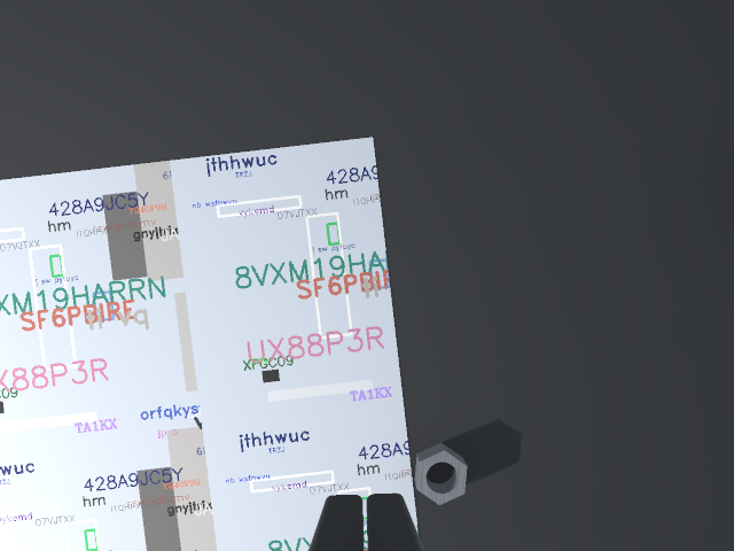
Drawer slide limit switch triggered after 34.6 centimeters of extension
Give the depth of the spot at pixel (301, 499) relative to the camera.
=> 23.4 centimeters.
